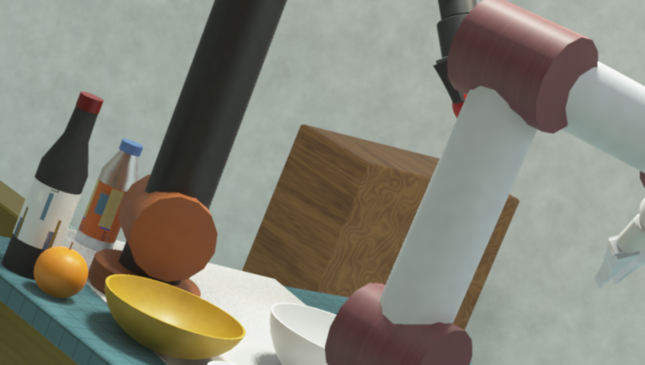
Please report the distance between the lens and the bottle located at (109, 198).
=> Approx. 2.8m
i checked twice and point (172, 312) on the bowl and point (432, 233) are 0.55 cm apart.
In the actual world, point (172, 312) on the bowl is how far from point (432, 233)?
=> 0.55 cm can't be right. It looks like about 0.55m.
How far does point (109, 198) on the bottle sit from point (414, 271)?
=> Approx. 0.77m
